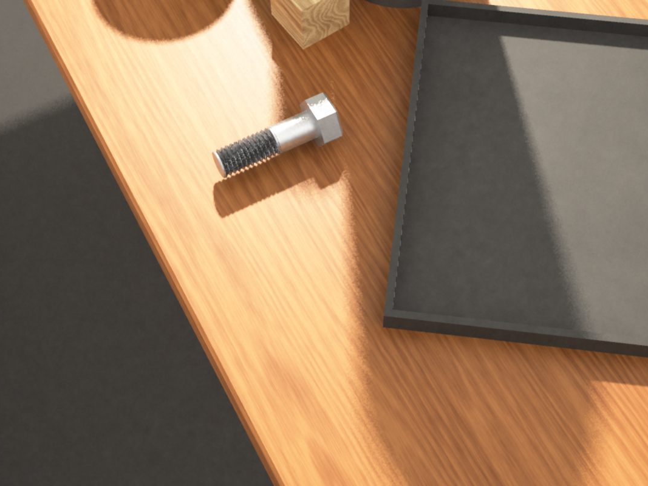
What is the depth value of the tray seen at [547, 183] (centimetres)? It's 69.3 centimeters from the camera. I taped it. 69.3
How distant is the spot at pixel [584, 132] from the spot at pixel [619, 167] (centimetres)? 3.3
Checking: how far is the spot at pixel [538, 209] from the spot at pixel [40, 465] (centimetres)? 107.6
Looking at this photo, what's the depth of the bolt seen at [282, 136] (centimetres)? 69.1
